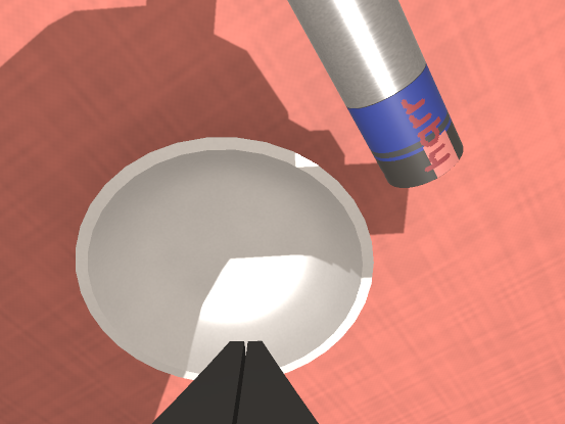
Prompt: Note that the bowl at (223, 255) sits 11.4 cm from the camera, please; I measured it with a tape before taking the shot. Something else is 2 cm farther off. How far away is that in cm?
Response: 13.4 cm

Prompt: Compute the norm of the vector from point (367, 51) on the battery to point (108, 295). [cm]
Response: 7.5 cm

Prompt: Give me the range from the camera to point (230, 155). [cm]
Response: 9.5 cm

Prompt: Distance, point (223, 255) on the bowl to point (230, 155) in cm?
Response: 2.9 cm

